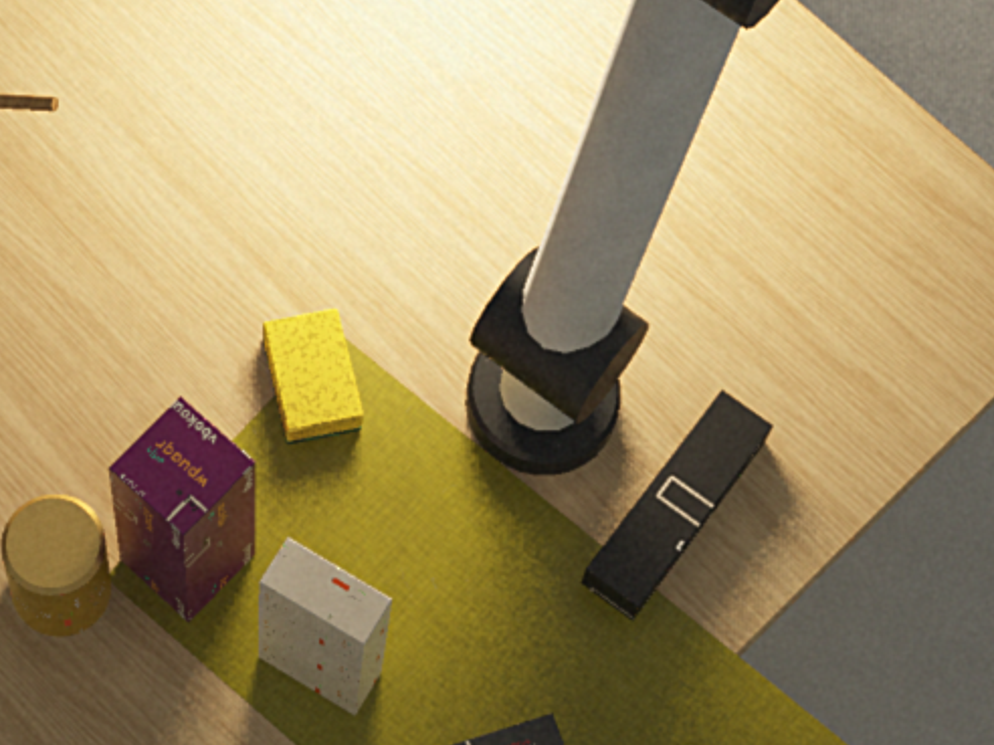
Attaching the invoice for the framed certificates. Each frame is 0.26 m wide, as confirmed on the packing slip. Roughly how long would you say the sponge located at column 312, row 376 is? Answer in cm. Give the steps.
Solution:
Depth ≈ 212.3 cm
Edges: (299, 316), (325, 434)
Apparent span = √((325 − 299)² + (434 − 316)²) = 121 px
Focal length ≈ 2800 px
Real span = depth × apparent span / focal length = 212.3 × 121 / 2800 = 9.2 cm
